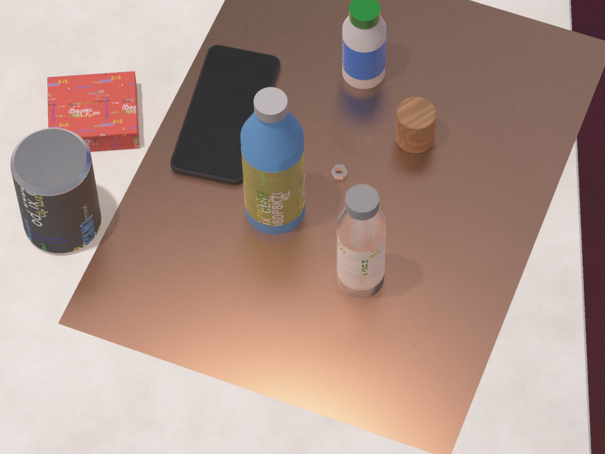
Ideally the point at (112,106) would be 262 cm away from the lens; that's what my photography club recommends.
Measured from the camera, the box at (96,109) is 214 cm away.
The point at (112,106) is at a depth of 214 cm.
